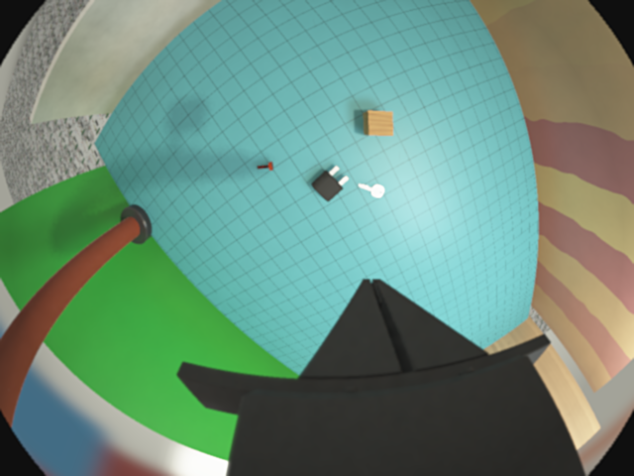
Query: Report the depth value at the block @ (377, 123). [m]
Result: 0.283 m
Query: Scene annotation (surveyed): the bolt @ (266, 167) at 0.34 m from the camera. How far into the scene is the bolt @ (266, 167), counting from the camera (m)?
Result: 0.34 m
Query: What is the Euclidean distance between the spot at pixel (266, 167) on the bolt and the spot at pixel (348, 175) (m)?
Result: 0.133 m
